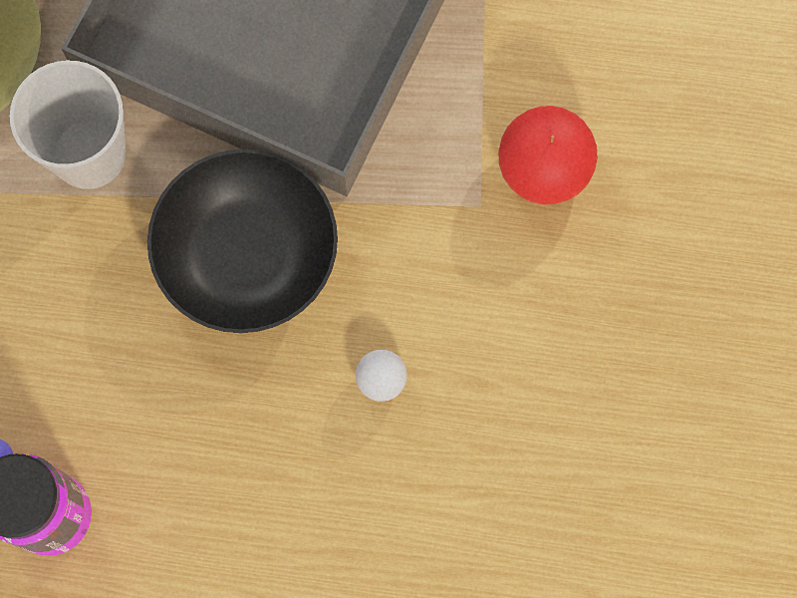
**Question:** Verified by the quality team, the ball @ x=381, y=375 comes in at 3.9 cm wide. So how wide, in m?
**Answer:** 0.039 m

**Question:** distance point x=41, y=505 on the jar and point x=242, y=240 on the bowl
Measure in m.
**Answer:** Approx. 0.287 m

